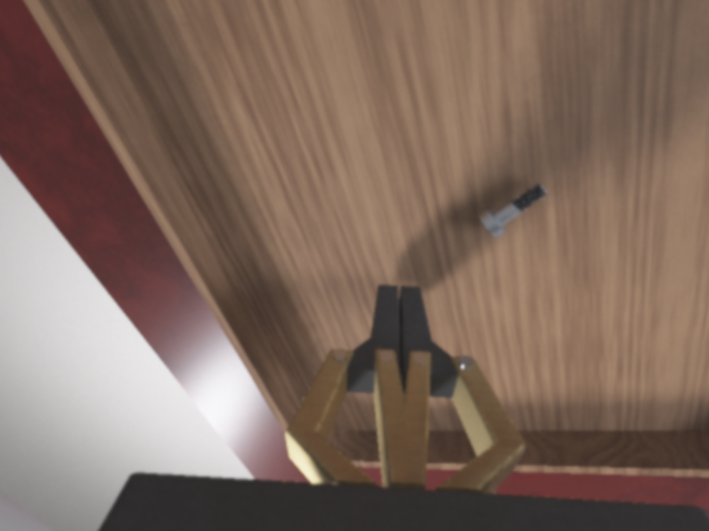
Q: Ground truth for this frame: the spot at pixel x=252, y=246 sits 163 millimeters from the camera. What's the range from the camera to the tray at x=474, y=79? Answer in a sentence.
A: The depth is 103 millimeters.
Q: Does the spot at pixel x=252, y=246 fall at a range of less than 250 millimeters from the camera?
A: Yep
